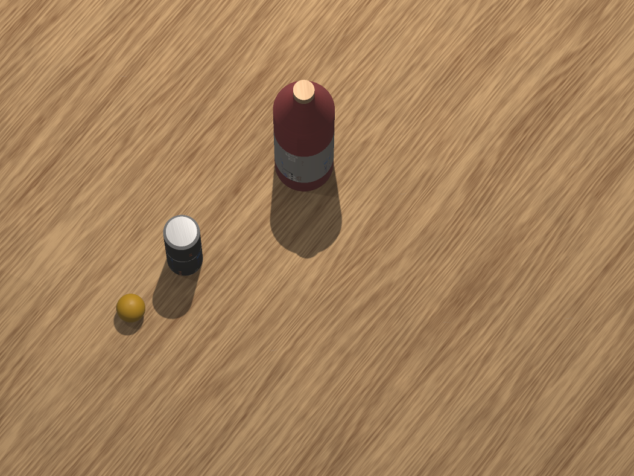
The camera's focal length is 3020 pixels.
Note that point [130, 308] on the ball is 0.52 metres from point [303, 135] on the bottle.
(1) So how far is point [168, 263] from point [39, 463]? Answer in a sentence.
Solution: The distance from point [168, 263] to point [39, 463] is 0.48 metres.
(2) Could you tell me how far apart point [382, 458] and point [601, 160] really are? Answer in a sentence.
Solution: From point [382, 458] to point [601, 160] it is 0.78 metres.
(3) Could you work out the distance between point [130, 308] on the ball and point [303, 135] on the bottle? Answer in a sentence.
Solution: Measured in 3D, the distance from point [130, 308] on the ball to point [303, 135] on the bottle is 0.52 metres.
